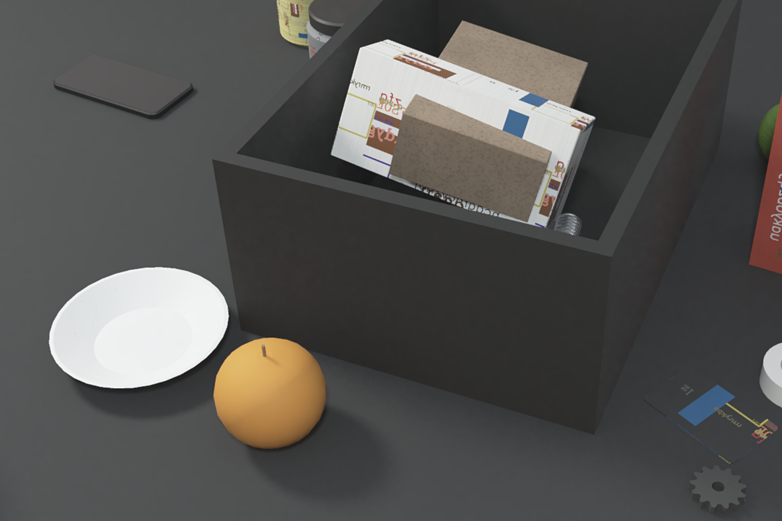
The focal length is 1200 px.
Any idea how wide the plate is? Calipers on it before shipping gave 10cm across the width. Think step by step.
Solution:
Physical size ≈ 10.0 cm (as stated)
So the width is 10.0 cm.
